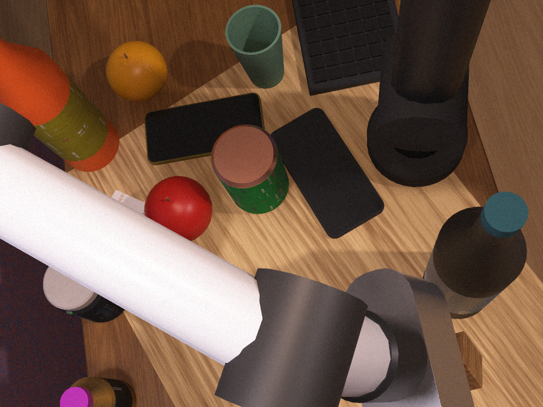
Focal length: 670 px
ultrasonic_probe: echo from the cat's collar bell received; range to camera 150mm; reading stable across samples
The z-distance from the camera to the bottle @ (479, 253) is 532mm.
